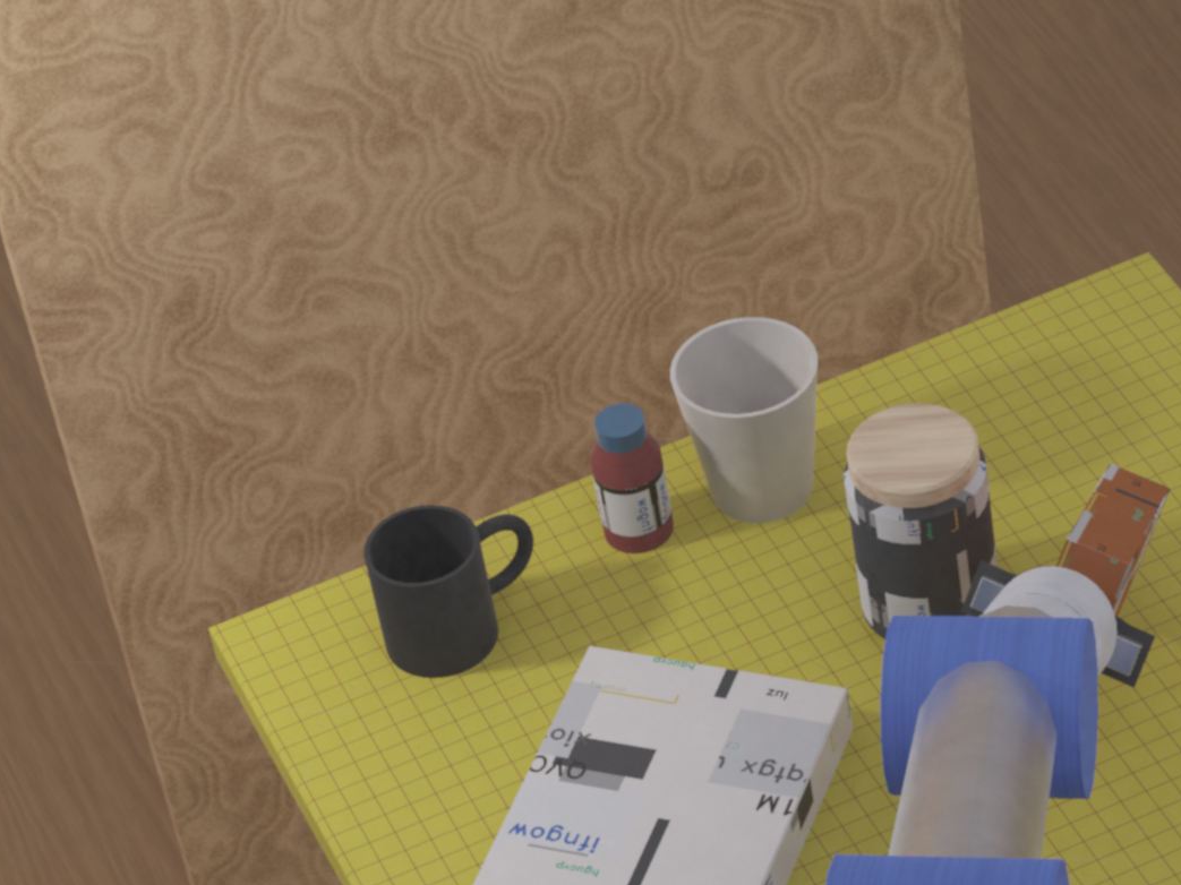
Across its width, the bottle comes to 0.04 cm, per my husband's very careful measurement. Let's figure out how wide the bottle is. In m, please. I think there's been a mix-up: it looks like 0.04 metres, not 0.04 cm.
